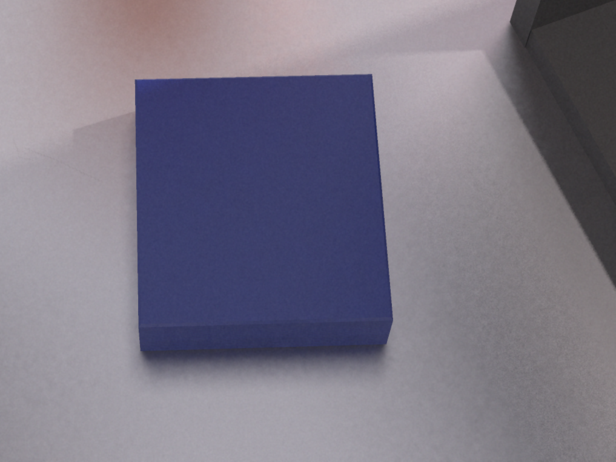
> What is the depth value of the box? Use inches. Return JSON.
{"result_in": 21.1}
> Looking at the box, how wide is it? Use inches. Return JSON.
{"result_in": 3.1}
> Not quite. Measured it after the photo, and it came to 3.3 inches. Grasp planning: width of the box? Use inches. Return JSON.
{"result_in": 3.3}
